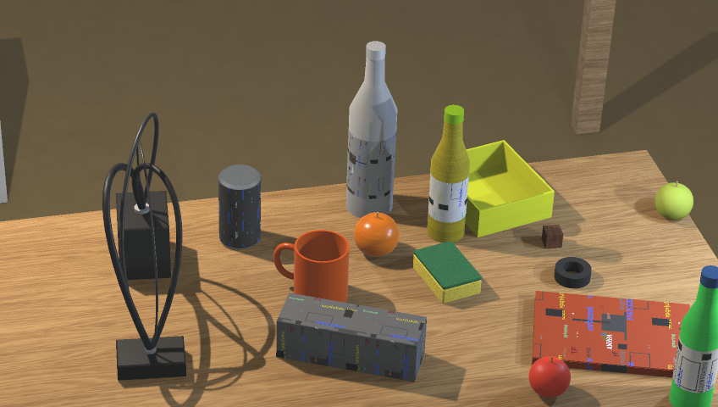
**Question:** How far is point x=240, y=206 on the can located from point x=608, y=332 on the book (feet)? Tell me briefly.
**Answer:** Approximately 2 feet.

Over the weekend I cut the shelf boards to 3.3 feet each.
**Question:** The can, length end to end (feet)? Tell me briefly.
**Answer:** Approximately 0.4 feet.

